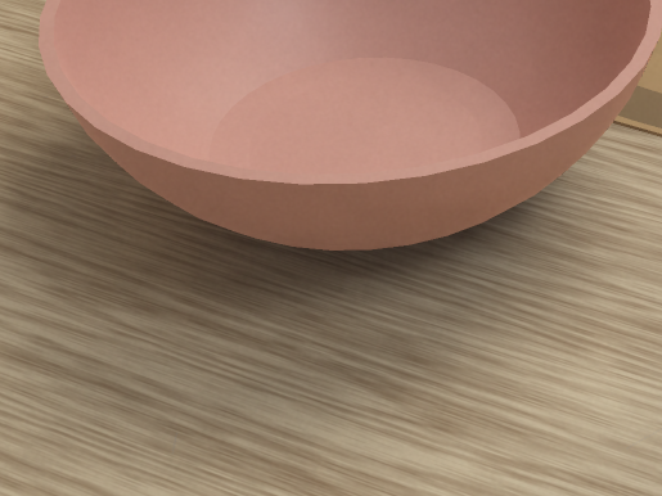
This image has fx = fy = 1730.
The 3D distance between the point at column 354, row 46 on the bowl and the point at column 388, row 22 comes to 0.01m.
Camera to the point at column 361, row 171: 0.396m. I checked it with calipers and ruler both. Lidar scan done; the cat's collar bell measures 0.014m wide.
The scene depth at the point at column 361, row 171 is 0.396m.
